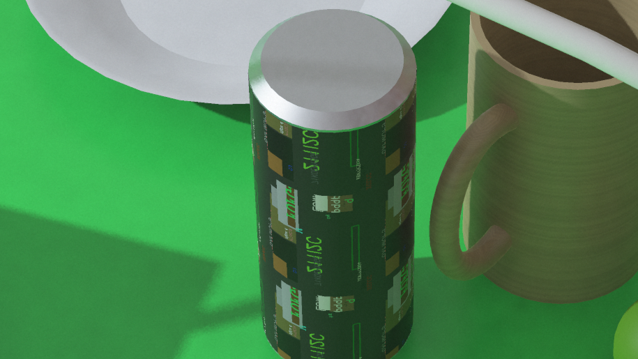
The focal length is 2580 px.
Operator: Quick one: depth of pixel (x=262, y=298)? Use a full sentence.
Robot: The range from the camera to pixel (x=262, y=298) is 34.9 in.
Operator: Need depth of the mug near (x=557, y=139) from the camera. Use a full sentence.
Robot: The mug near (x=557, y=139) is at a depth of 33.4 in.
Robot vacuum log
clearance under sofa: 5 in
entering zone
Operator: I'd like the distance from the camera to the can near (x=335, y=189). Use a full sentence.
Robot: The scene depth at the can near (x=335, y=189) is 32 in.
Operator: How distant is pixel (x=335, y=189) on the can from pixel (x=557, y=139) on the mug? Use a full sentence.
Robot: The vector from pixel (x=557, y=139) on the mug to pixel (x=335, y=189) on the can has a length of 3.3 in.
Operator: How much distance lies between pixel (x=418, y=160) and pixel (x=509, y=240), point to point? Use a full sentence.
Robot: The segment joining pixel (x=418, y=160) and pixel (x=509, y=240) has a length of 3 in.
